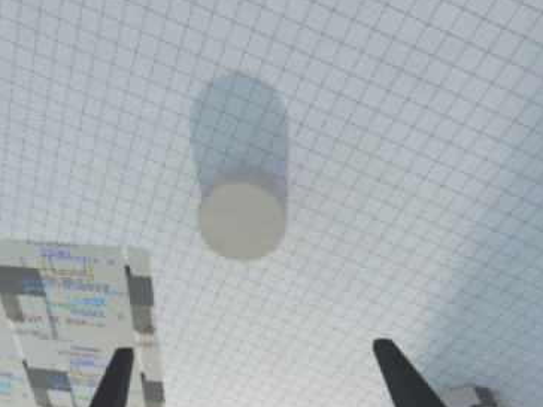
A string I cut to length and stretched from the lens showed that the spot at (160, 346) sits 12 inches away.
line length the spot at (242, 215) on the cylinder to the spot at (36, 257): 6 inches.
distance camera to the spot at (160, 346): 12 inches.
